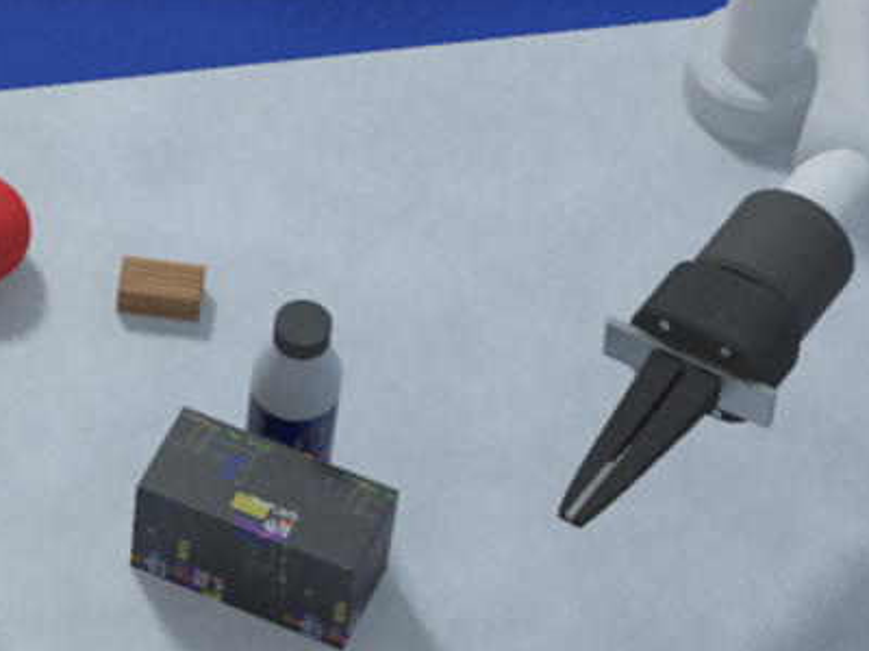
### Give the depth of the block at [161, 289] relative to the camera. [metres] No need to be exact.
2.6 m

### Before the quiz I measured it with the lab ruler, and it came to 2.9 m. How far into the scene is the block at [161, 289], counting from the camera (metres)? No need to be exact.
2.9 m

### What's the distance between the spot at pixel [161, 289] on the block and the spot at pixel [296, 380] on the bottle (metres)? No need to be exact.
0.2 m

